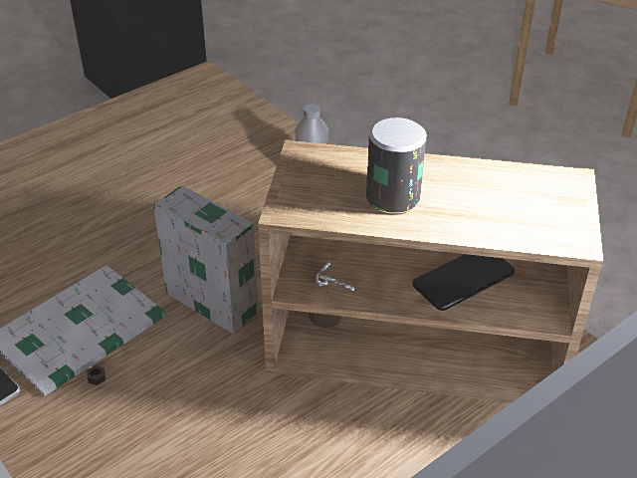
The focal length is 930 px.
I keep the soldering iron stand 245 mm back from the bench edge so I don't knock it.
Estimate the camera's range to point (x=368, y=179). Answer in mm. It's 1238 mm away.
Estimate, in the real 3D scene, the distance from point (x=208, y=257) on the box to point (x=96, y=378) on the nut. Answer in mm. I get 250 mm.
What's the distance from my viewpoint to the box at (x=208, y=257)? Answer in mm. Roughly 1411 mm from the viewpoint.
